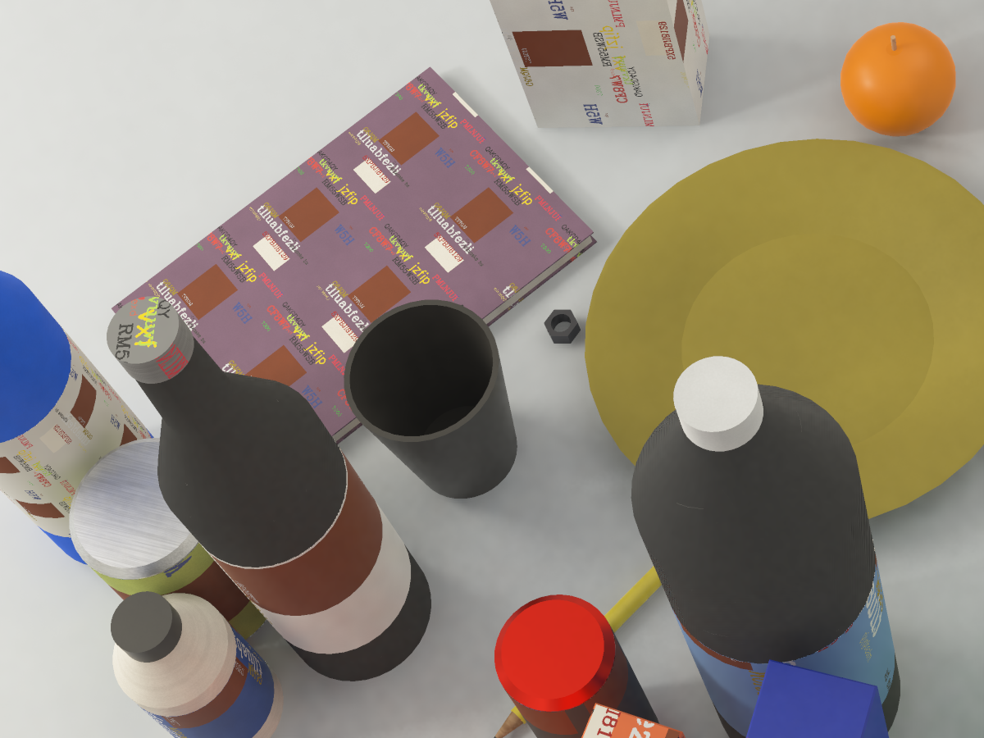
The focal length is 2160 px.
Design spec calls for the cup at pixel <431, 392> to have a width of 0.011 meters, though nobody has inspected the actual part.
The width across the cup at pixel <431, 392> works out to 0.074 meters.
